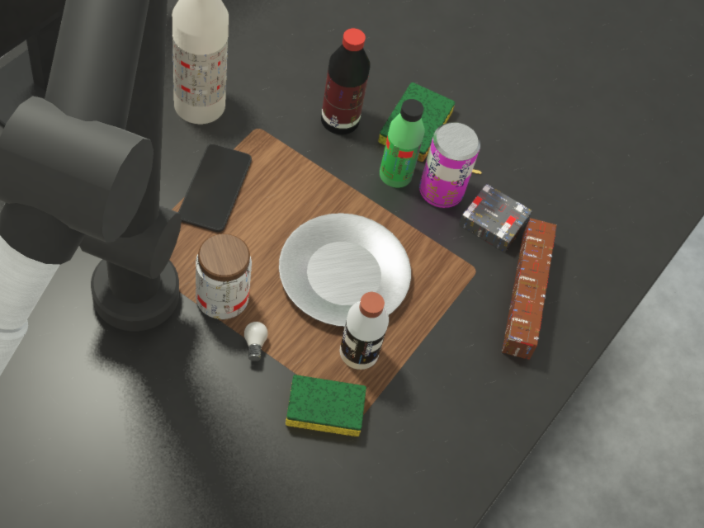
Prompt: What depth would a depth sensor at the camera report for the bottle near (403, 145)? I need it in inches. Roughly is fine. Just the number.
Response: 63

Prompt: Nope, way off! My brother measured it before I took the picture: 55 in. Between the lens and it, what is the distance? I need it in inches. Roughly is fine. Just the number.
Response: 55

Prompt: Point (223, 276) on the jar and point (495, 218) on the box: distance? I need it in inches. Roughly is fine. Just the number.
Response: 15

